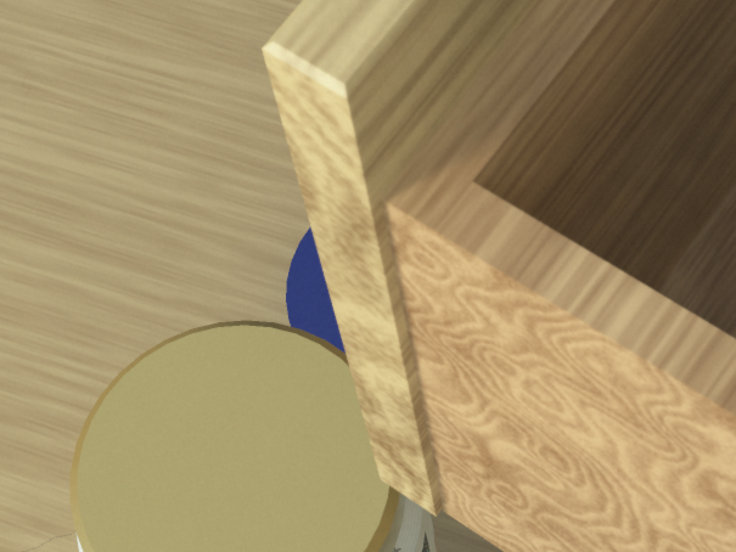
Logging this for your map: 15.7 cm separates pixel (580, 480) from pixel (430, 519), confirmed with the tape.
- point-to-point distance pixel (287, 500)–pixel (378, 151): 17.5 cm
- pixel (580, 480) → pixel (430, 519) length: 15.7 cm
